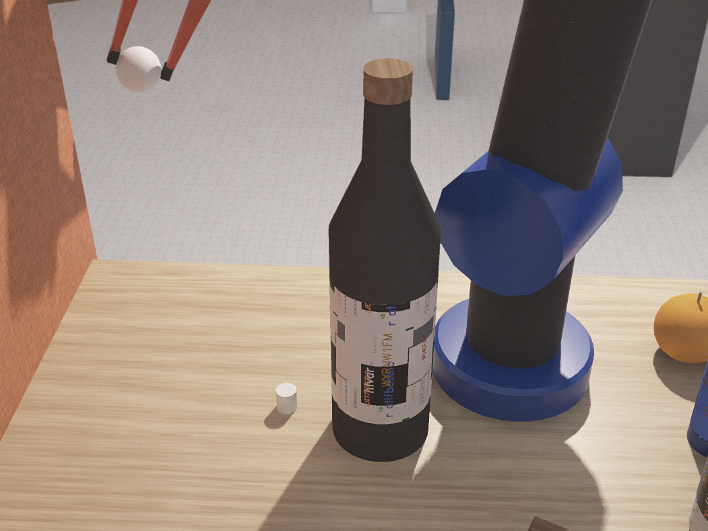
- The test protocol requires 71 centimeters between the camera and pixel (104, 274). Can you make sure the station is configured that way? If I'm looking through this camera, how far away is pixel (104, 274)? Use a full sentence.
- Pixel (104, 274) has a depth from the camera of 89.7 centimeters.
